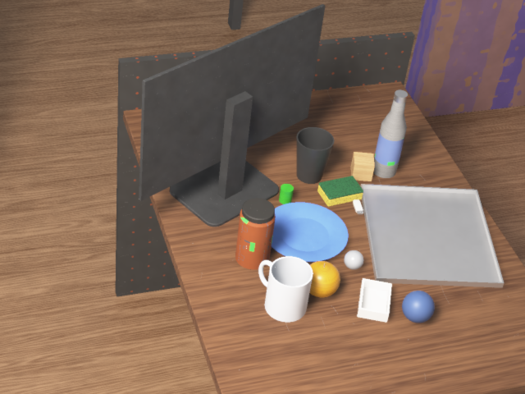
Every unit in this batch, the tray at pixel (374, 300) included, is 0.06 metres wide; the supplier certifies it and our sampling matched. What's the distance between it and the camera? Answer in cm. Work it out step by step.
Actual size ≈ 6.0 cm (your figure)
Opposite edges: (360, 297), (389, 302)
Size in the image = √((389 − 360)² + (302 − 297)²) = 29 px
Focal length ≈ 1080 px
Distance = focal length × actual size ÷ size in the image = 1080 × 6.0 ÷ 29 = 223.4 cm
